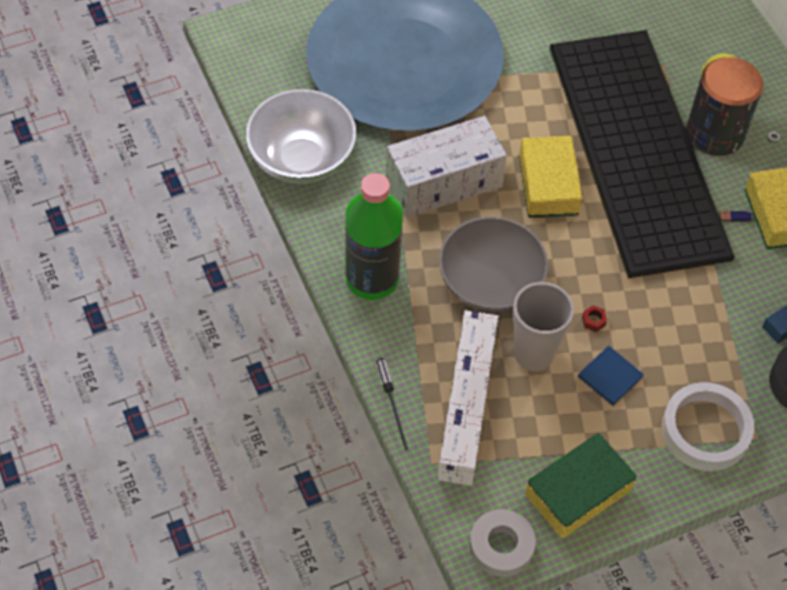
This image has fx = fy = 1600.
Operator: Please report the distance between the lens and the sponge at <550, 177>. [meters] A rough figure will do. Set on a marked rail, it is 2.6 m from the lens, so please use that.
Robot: 2.6 m
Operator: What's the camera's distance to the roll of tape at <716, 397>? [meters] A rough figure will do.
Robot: 2.4 m
